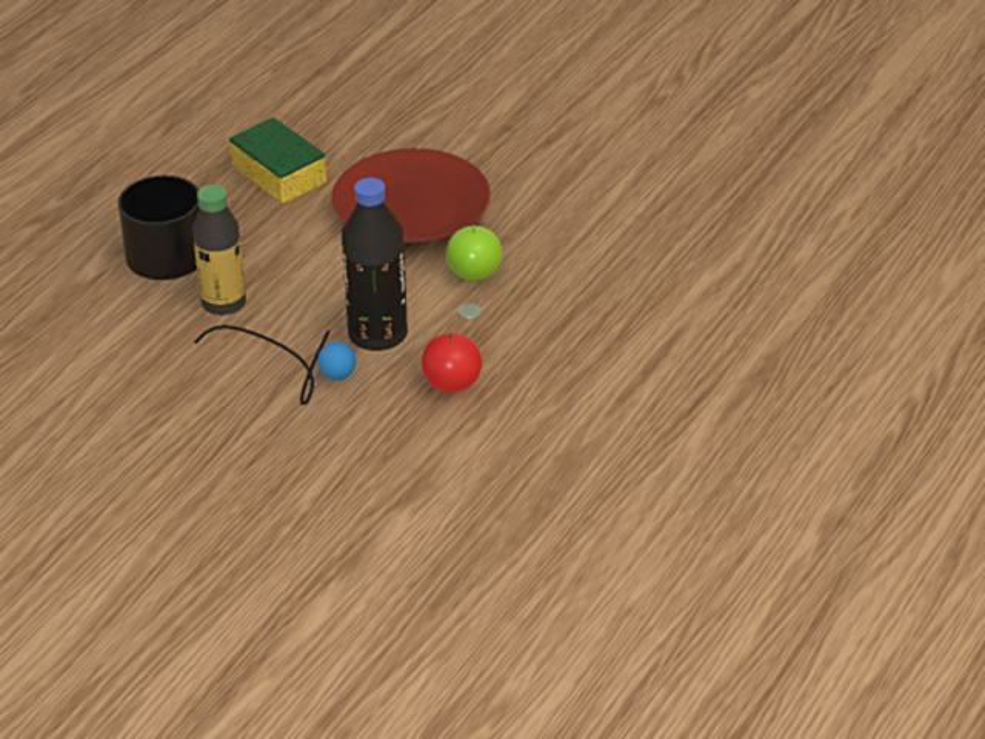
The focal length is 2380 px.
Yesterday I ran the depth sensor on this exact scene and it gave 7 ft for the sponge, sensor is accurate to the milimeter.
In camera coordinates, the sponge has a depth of 7 ft.
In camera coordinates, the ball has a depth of 6 ft.
